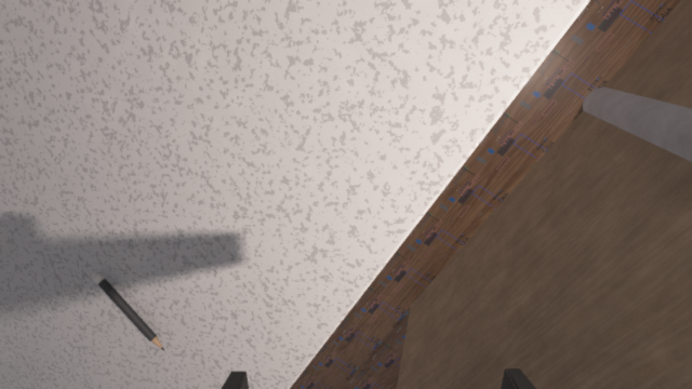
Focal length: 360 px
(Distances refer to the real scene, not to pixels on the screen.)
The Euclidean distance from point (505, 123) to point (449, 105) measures 97.3 cm.
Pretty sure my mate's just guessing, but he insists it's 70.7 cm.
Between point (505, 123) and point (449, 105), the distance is 97.3 cm.
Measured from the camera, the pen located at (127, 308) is 33.3 cm away.
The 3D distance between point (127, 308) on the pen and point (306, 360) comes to 17.5 cm.
